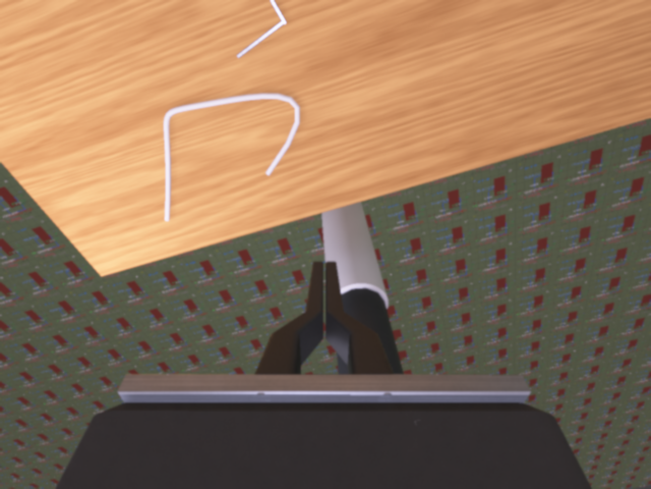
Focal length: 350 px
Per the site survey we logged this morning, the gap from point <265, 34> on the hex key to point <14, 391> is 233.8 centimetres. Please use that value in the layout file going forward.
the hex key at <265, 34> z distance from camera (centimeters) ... 29.1
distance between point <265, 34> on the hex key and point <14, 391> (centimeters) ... 233.8
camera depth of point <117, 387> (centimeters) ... 181.4
